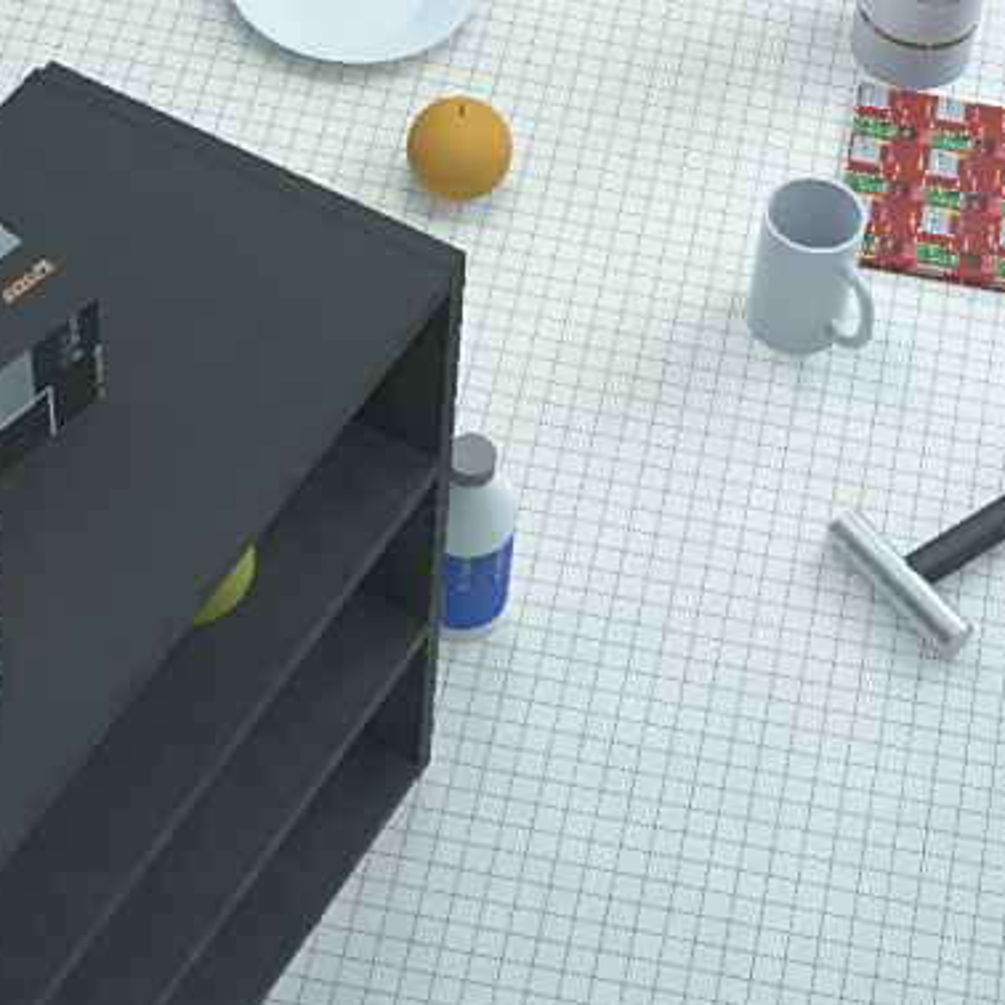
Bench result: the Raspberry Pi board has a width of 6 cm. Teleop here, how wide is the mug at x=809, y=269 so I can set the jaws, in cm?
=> 7
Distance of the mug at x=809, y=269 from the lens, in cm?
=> 202
